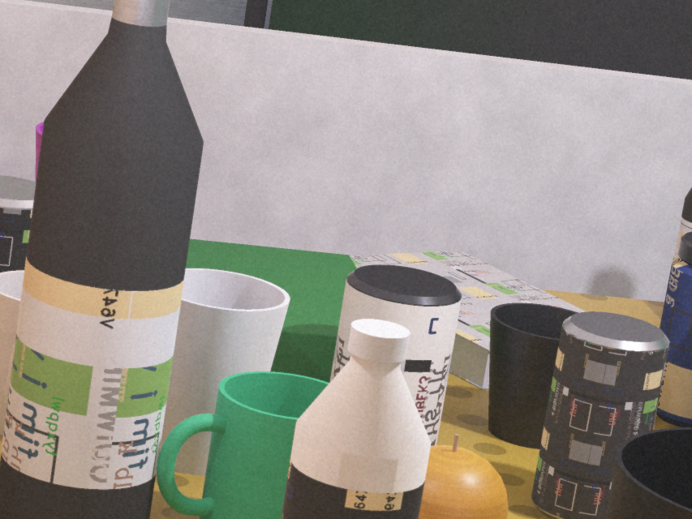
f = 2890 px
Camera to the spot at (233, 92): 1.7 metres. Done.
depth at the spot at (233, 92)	1.7 metres
